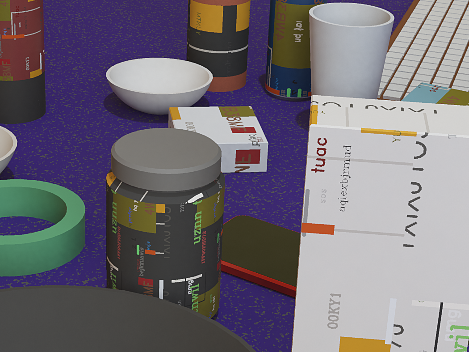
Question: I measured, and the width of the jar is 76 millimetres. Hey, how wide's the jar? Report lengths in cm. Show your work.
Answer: Physical size ≈ 7.6 cm (as stated)
Answer: 7.6 cm
